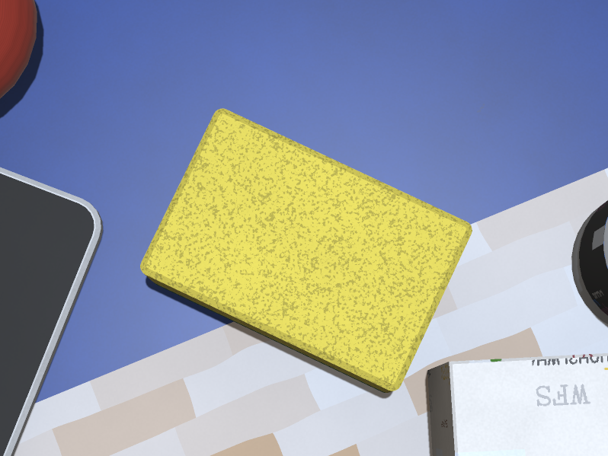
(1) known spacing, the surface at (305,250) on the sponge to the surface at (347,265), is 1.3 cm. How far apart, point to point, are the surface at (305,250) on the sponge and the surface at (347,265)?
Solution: 1.3 cm
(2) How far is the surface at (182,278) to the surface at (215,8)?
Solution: 10 cm
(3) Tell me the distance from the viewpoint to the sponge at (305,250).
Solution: 45.8 cm
